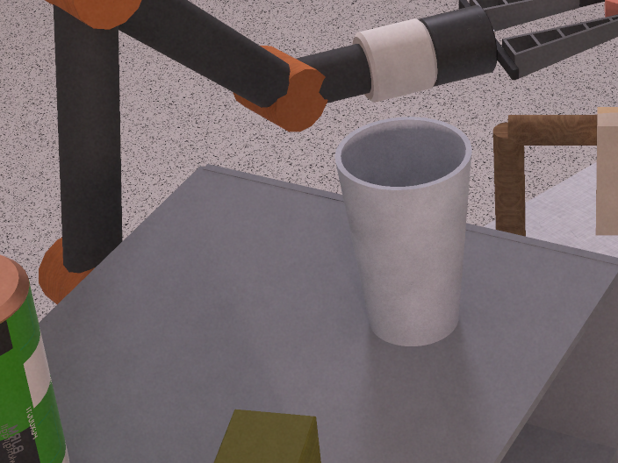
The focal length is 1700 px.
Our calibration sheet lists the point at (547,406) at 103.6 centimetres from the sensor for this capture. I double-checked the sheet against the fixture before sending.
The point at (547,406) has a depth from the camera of 103.6 centimetres.
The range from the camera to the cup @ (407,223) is 85.1 centimetres.
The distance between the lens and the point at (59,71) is 107.2 centimetres.
